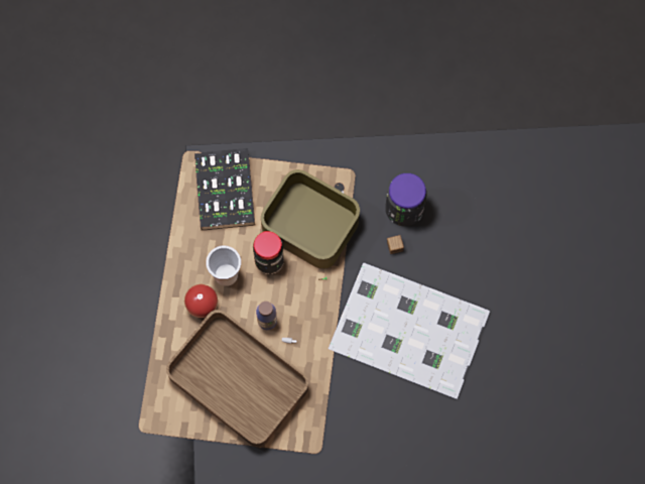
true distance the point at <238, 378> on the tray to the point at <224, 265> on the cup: 0.8ft
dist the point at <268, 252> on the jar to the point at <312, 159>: 1ft
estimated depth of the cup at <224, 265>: 10.1ft
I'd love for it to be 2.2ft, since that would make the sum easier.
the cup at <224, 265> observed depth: 10.1ft
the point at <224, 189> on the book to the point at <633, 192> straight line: 3ft
